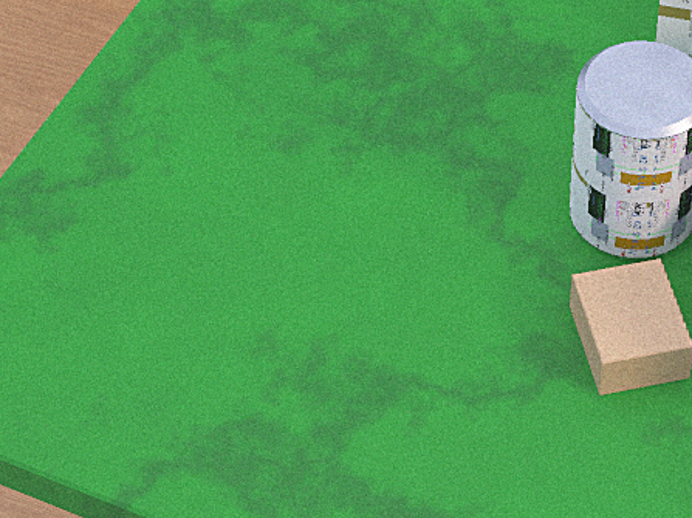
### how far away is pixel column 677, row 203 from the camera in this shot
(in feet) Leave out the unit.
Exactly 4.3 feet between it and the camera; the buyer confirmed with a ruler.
4.3

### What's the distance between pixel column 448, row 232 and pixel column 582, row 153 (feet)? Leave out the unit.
0.3

